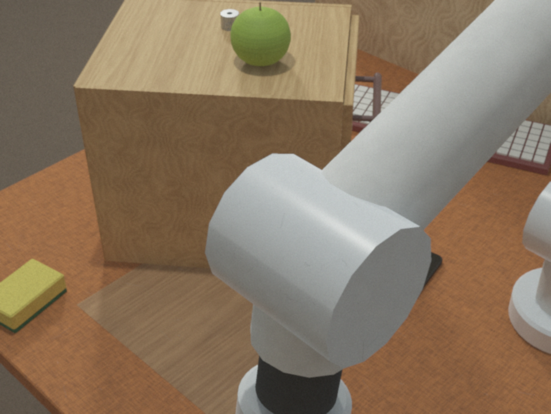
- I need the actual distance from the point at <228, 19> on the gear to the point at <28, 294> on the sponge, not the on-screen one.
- 43 cm
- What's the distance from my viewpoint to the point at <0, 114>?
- 272.1 cm
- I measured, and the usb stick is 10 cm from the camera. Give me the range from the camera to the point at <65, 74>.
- 293.2 cm
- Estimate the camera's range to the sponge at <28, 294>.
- 102.7 cm
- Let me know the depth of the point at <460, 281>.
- 108.7 cm
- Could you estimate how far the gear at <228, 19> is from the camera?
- 105.5 cm
